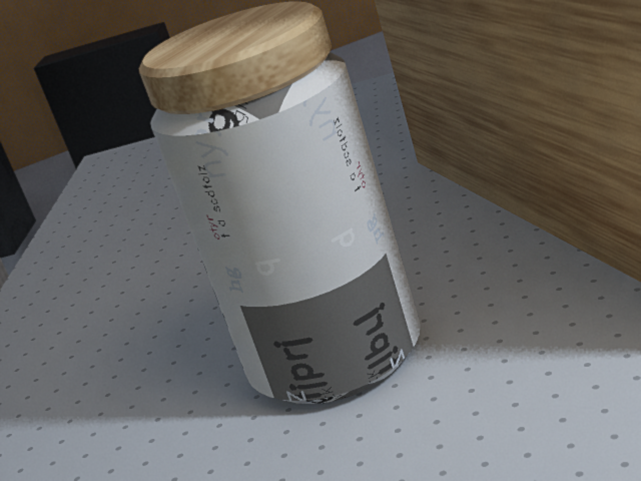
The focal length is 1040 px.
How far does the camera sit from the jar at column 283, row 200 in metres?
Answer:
0.319
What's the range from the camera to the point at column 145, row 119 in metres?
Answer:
3.534
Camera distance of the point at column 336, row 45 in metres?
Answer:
4.086
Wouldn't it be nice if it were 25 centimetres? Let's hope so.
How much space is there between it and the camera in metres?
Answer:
4.086
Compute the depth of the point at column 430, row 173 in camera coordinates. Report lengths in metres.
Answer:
0.508
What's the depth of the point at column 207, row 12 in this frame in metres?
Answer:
3.888
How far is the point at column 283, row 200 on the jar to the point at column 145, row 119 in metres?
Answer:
3.292
